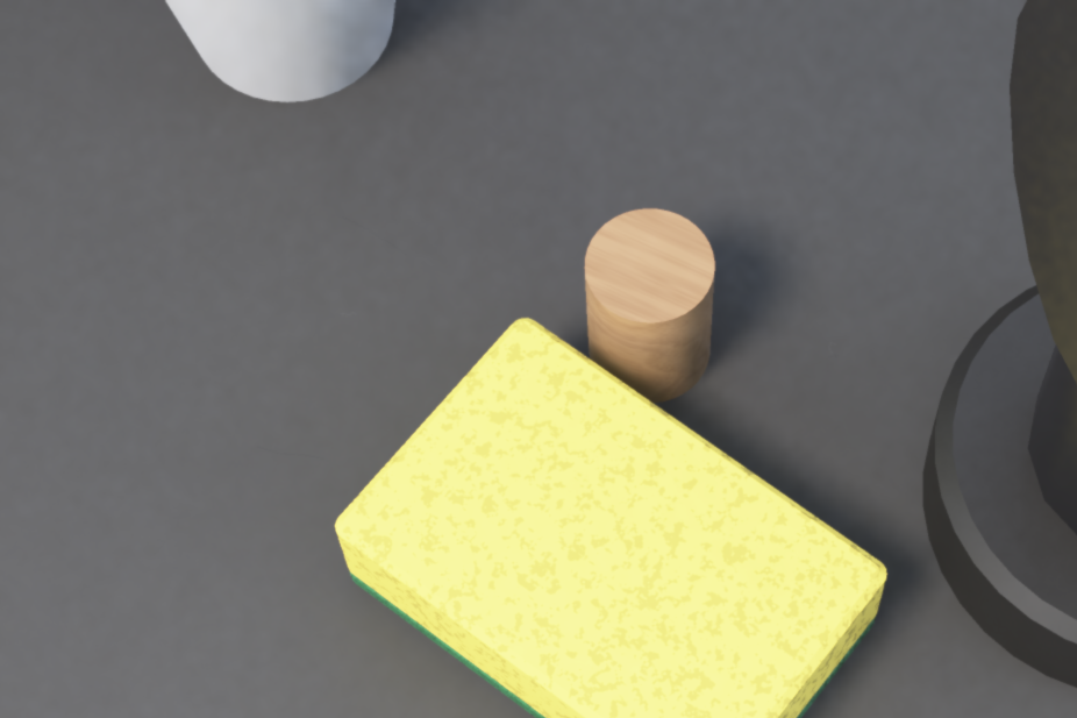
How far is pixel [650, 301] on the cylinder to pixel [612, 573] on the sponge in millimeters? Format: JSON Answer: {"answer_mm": 69}
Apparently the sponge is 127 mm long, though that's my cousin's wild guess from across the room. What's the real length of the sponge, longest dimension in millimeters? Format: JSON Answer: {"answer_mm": 116}
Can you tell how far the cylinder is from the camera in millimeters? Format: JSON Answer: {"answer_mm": 564}
